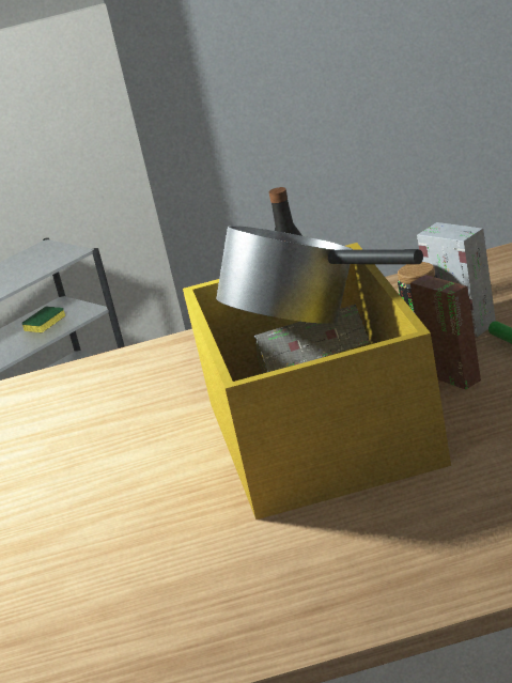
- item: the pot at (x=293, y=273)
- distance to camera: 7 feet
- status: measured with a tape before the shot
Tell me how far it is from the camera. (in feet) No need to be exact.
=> 7 feet.
